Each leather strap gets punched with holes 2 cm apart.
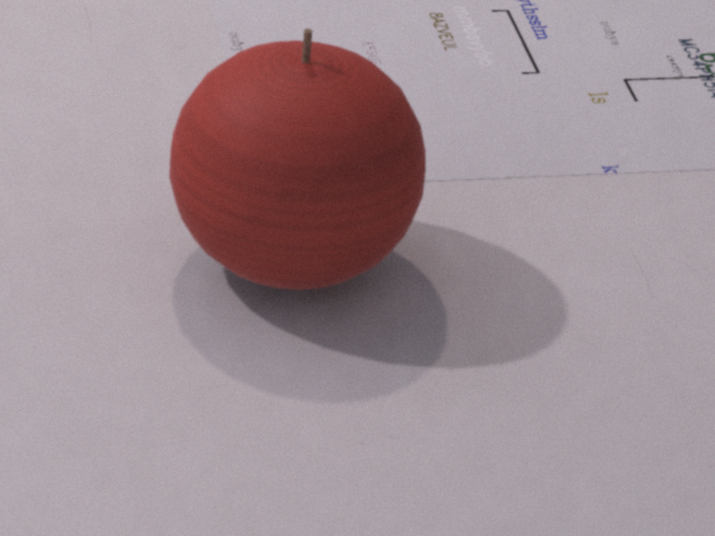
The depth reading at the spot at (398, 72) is 103 cm.
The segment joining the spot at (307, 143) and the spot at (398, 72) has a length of 16.4 cm.
